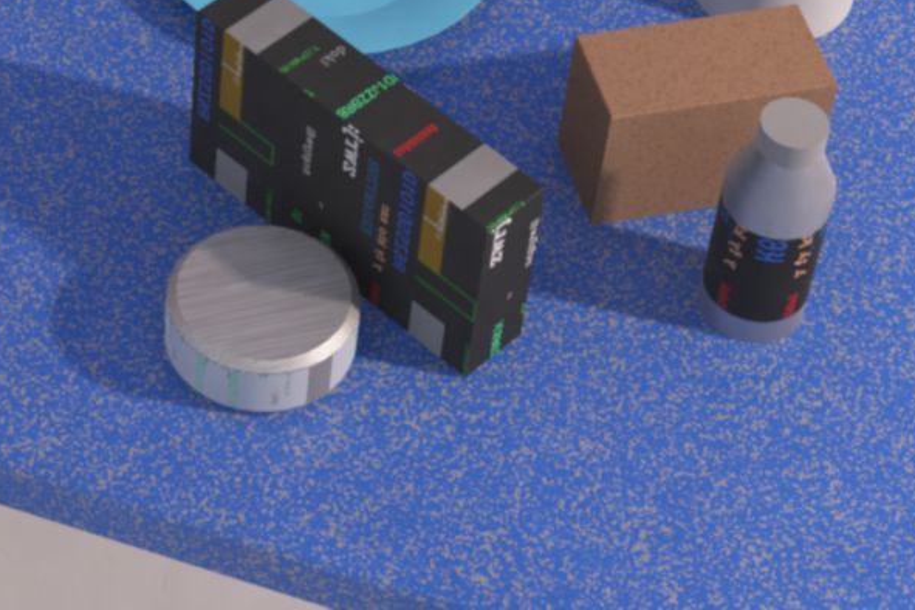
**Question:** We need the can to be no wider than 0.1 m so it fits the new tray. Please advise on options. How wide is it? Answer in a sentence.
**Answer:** The can measures 0.08 m across.

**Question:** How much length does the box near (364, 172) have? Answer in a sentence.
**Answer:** The longest visible dimension of the box near (364, 172) is 0.19 m.

